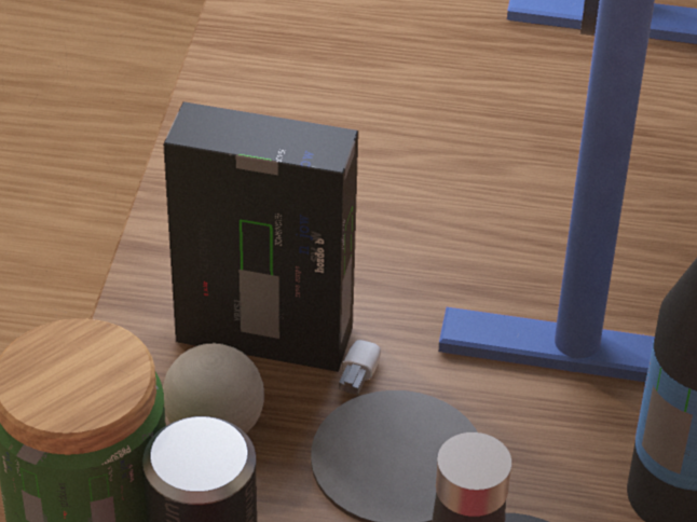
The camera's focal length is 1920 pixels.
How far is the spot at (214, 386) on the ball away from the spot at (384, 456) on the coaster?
106 mm
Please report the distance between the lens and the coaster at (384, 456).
1074 mm
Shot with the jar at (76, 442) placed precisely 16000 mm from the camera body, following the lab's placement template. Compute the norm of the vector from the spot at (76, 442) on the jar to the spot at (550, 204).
441 mm
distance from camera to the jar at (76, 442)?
Roughly 896 mm. The 16000 mm figure must have the wrong number or unit.
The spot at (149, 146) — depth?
2328 mm
